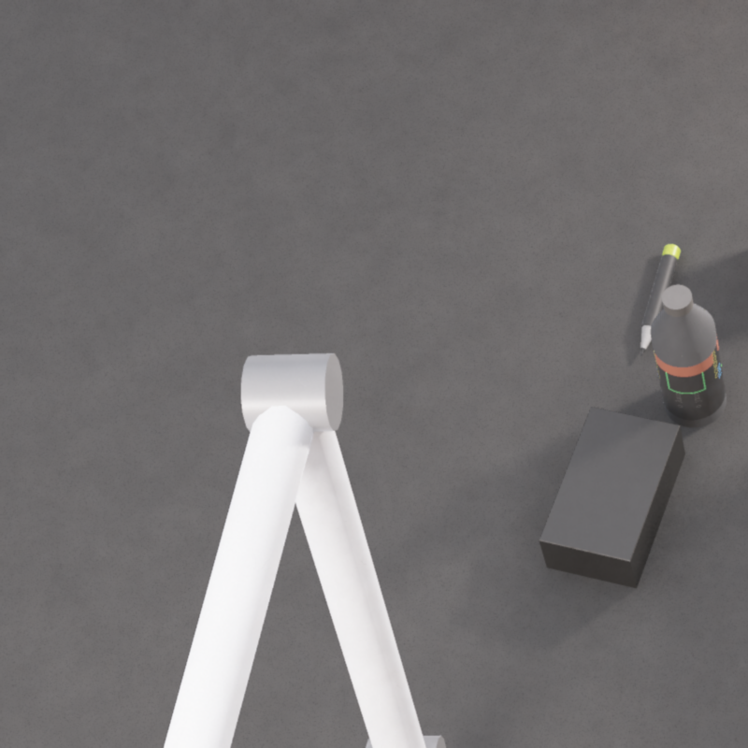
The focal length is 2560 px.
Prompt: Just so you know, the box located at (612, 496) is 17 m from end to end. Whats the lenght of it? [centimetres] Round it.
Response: Roughly 17 centimetres. The 17 m figure must have the wrong number or unit.

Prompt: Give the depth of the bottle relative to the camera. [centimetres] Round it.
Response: 257 centimetres.

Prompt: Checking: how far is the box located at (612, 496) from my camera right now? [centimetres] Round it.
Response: 257 centimetres.

